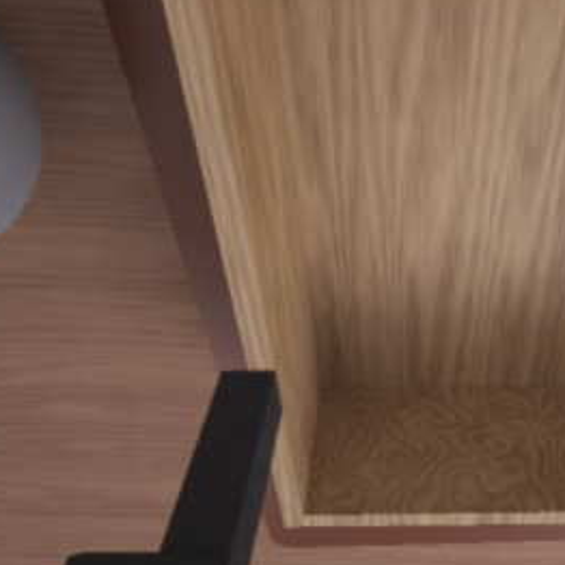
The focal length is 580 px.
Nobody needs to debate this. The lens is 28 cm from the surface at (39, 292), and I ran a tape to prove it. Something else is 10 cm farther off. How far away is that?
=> 38 cm
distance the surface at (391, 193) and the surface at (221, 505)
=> 14 cm
